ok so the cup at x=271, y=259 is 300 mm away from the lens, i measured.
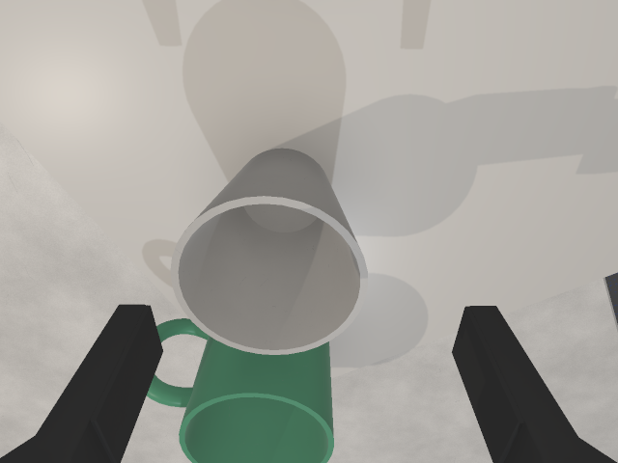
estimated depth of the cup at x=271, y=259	300 mm
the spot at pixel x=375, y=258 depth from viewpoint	346 mm
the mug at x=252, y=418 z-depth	356 mm
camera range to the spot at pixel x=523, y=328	388 mm
